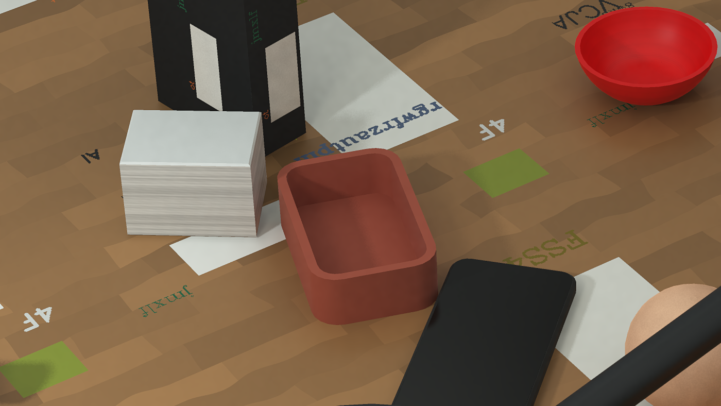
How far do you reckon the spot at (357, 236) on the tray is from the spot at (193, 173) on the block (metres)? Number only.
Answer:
0.09
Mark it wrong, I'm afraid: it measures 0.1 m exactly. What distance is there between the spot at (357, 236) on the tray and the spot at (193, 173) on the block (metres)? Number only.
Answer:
0.1
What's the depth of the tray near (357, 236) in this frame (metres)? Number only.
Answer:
1.84
